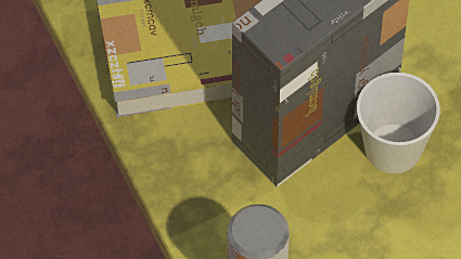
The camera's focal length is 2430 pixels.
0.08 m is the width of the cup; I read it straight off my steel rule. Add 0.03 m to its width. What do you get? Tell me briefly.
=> That would be 0.11 m.
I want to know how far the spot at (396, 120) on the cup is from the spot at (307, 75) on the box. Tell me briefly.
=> I get 0.21 m.
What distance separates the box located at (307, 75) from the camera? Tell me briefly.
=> 2.29 m.
